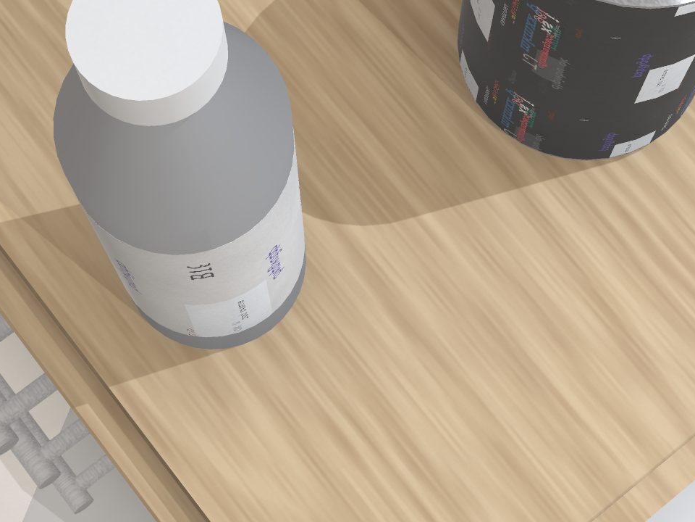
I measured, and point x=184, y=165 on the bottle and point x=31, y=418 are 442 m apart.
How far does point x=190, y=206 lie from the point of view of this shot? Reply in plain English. I'd estimate 326 mm.
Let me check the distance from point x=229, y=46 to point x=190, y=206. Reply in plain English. Straight line: 35 mm.
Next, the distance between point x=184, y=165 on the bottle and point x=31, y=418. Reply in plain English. That 442 m doesn't fit this picture. I'd estimate 442 mm.
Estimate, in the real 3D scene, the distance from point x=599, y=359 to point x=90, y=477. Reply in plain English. Around 354 mm.
